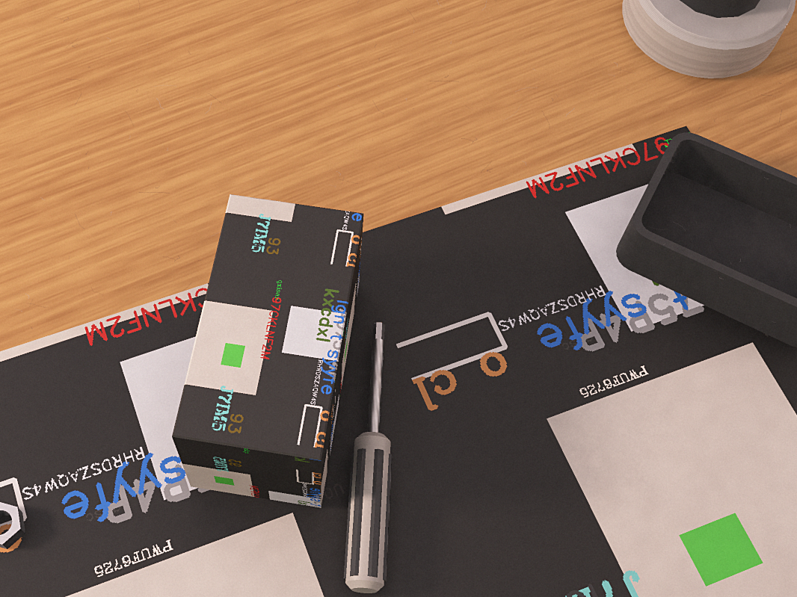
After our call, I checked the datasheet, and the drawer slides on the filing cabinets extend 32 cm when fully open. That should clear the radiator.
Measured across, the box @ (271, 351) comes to 7.1 cm.
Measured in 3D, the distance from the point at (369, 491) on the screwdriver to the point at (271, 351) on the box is 9 cm.
